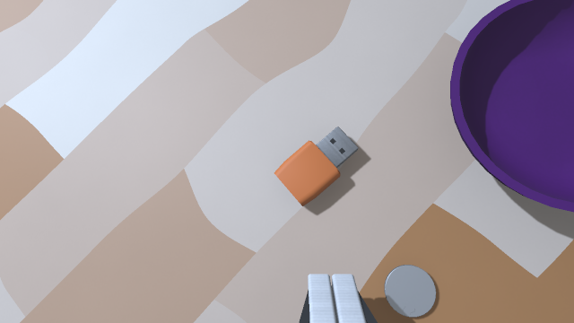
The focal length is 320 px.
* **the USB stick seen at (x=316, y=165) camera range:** 12 centimeters
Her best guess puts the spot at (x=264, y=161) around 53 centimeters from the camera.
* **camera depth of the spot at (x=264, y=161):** 14 centimeters
